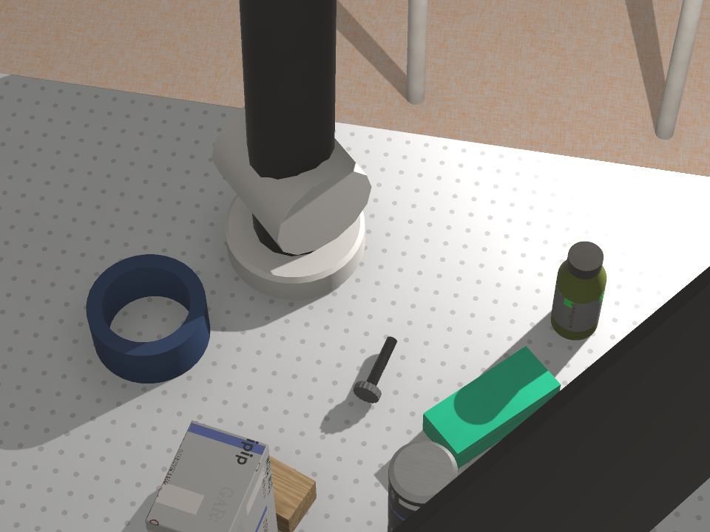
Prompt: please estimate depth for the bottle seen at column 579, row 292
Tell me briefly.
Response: It's roughly 151.1 centimeters from the lens.

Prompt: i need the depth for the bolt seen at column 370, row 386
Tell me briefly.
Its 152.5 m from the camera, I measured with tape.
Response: It looks closer to 152.5 centimeters, so I'd double-check that 152.5 m.

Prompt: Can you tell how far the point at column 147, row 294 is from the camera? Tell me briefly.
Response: Somewhere near 160 centimeters.

